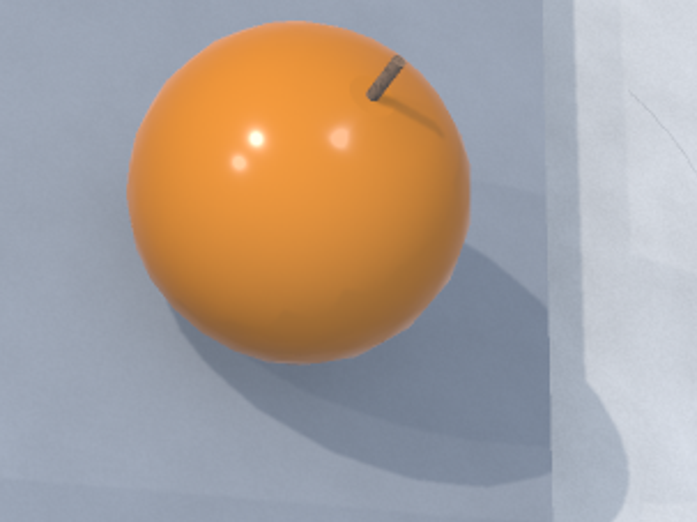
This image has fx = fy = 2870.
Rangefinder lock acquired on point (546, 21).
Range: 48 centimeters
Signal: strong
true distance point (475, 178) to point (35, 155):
7.3 centimeters.
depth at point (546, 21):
48 centimeters.
